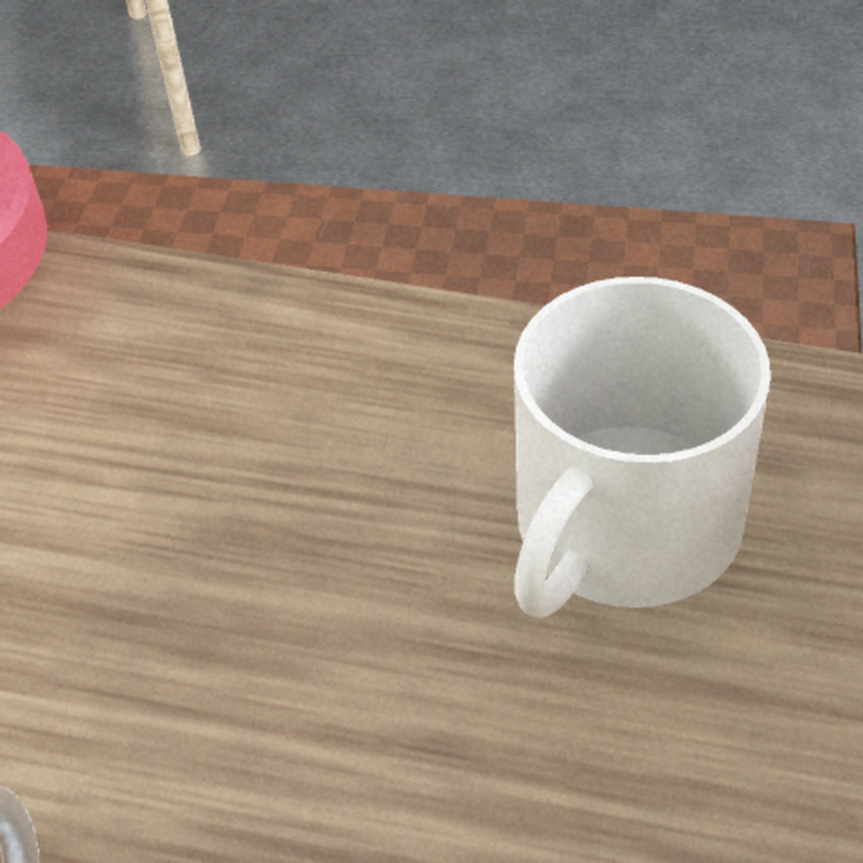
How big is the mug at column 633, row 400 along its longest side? 11.6 centimetres.
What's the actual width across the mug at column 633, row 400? 8.1 centimetres.
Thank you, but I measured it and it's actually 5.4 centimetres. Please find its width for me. 5.4 centimetres.
